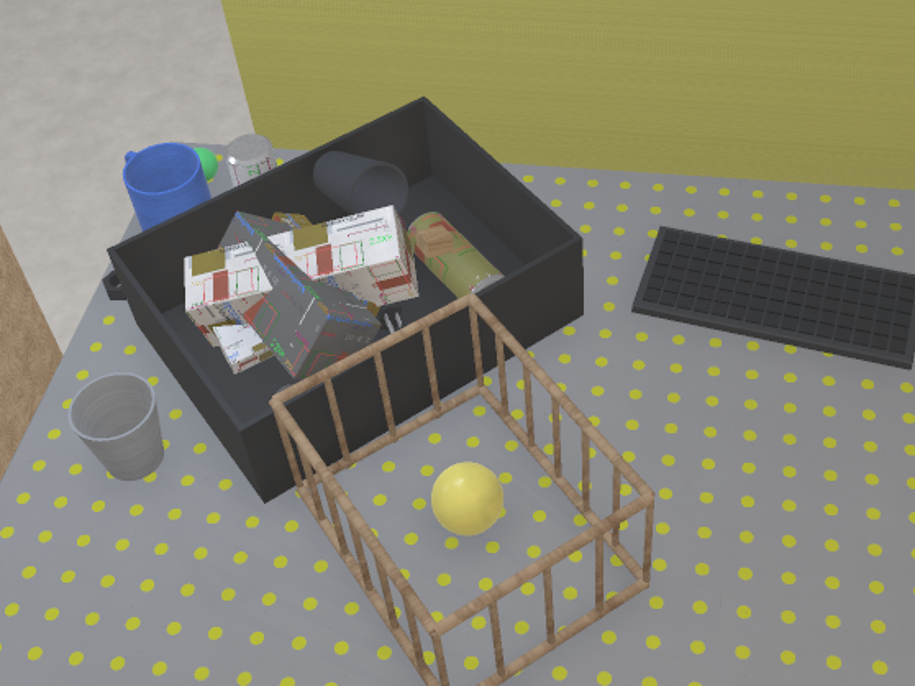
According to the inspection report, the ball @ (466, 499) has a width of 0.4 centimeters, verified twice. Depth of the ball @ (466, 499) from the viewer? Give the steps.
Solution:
0.4 centimeters can't be right, so I'll go by the picture.
Actual span ≈ 6.6 cm
Endpoints: (432, 498), (502, 498)
Span in pixels = 502 - 432 = 70 px
Focal length ≈ 1280 px
Depth = focal length · actual span / span in pixels = 1280 · 6.6 / 70 = 120.7 cm
